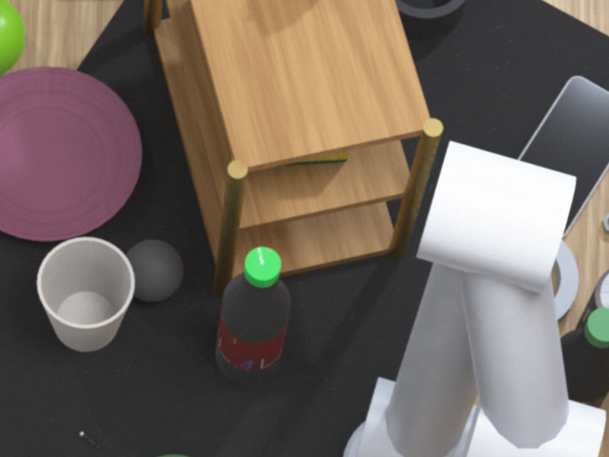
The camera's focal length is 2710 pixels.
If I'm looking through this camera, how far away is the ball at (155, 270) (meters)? about 2.46 meters
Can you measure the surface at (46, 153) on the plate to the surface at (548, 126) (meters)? about 0.48 meters
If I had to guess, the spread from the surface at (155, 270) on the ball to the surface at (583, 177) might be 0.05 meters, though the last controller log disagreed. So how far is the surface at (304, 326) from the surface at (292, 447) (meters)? about 0.12 meters
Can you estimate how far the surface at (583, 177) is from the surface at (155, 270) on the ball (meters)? about 0.42 meters
